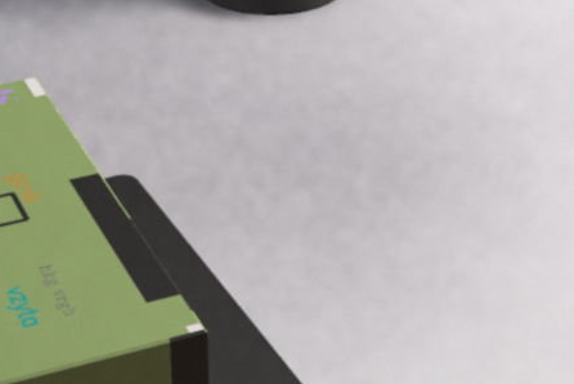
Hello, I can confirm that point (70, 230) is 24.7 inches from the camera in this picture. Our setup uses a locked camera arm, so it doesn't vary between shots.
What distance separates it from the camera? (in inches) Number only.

24.7

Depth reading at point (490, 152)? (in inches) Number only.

50

